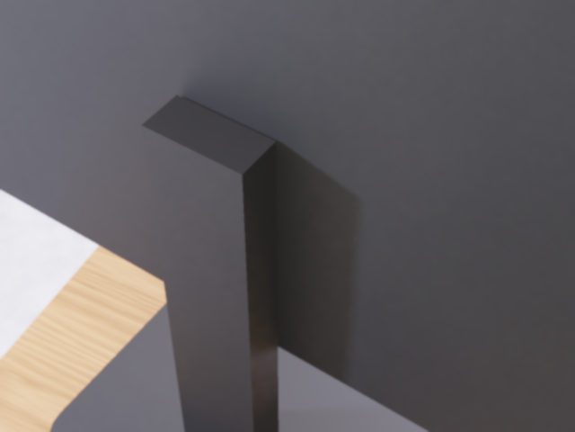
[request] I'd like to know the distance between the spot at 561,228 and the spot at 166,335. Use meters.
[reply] 0.383m
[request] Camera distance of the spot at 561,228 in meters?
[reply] 0.372m
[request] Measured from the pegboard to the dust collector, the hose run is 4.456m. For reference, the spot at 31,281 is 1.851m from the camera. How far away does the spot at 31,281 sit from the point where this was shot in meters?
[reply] 1.851m
